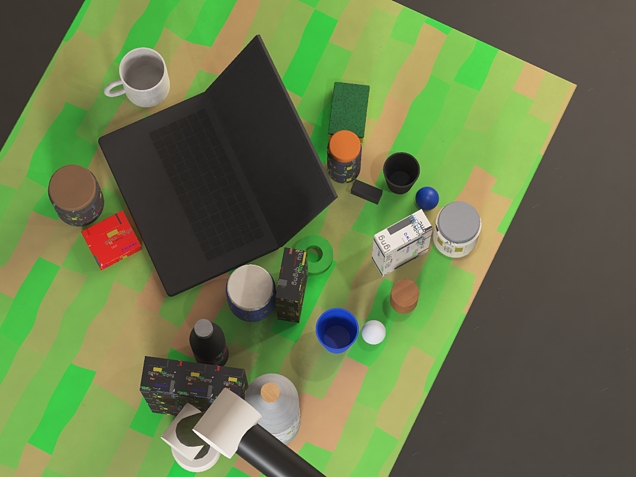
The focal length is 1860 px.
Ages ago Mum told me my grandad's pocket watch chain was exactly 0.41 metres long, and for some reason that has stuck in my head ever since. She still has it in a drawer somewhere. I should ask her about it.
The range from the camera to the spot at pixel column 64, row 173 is 3.25 metres.
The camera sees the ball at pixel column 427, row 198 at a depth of 3.31 metres.
